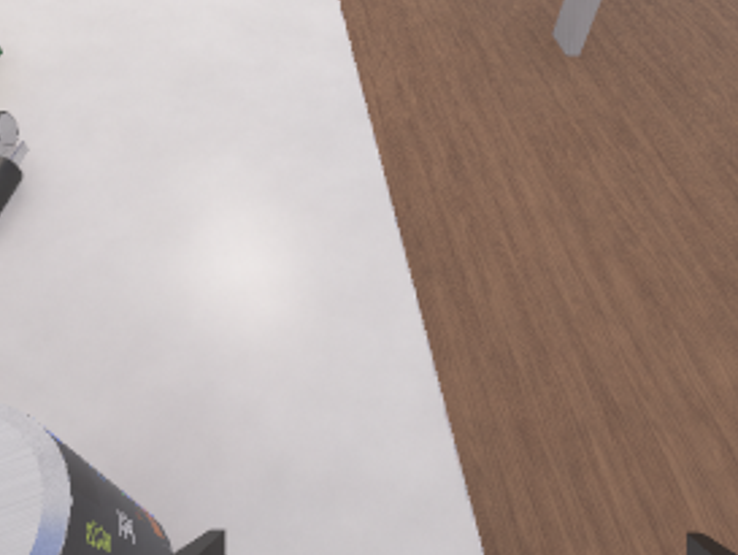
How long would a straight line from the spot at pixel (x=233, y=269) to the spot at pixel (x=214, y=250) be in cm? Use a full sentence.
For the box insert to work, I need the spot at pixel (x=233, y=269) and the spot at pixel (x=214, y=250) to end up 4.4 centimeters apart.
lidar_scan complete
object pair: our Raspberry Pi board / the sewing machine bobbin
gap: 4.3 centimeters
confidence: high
Going straight from the spot at pixel (x=233, y=269) to the spot at pixel (x=214, y=250) covers 1.8 centimeters.

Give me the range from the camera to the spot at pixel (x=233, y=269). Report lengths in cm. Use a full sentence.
The camera sees the spot at pixel (x=233, y=269) at a depth of 31 centimeters.

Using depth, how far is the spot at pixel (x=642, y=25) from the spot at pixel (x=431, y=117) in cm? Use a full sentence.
The 3D distance between the spot at pixel (x=642, y=25) and the spot at pixel (x=431, y=117) comes to 106.1 centimeters.

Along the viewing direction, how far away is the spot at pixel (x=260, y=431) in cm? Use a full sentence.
The distance between the lens and the spot at pixel (x=260, y=431) is 25.4 centimeters.

